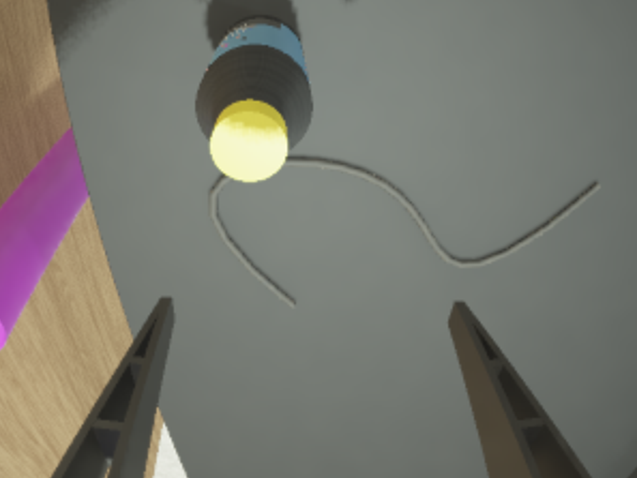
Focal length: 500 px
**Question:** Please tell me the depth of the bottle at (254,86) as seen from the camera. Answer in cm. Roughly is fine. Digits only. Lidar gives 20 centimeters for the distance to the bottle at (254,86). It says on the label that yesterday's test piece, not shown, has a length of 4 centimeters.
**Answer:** 20

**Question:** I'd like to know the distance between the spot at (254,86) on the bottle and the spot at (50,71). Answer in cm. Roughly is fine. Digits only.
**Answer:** 73

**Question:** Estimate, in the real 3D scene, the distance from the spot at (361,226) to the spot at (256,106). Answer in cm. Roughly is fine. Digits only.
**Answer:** 22

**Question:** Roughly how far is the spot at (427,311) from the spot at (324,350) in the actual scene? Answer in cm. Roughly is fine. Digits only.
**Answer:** 10

